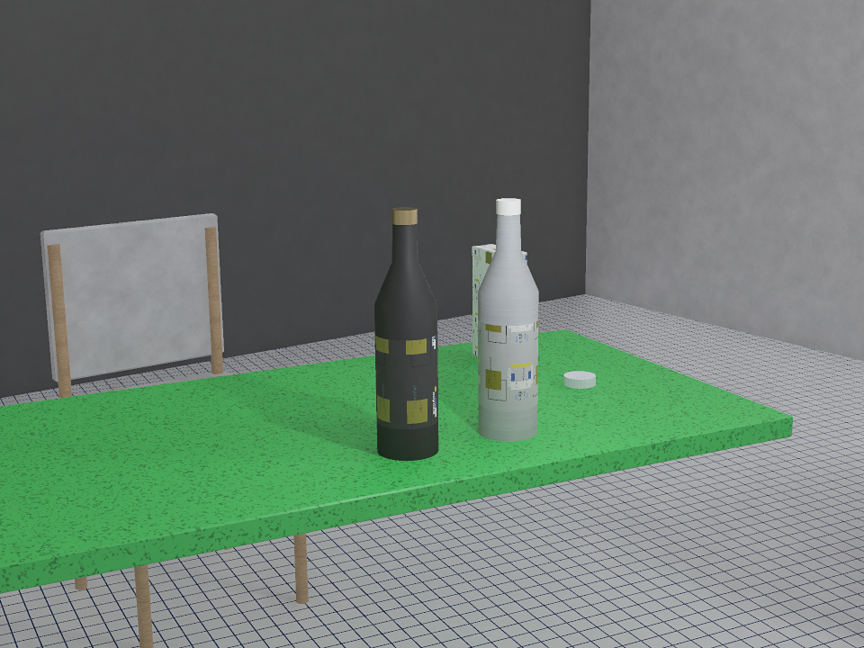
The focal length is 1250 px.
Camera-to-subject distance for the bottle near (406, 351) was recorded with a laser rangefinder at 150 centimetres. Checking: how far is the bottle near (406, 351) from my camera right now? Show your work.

Depth = 150.0 cm (your figure)
No estimate is needed, so the answer is 150.0 cm.
